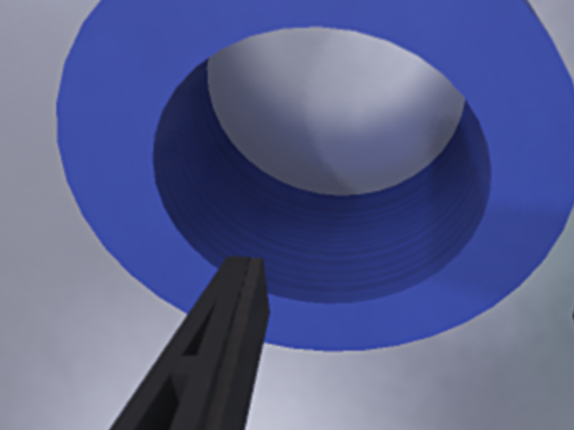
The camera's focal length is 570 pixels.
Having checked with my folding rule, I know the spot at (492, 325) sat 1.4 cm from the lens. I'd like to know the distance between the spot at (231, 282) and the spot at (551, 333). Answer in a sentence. They're about 16.6 cm apart.
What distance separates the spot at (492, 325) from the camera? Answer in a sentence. That 1.4 cm doesn't fit this picture. I'd estimate 22.1 cm.
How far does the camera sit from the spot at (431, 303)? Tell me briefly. 14.9 cm.
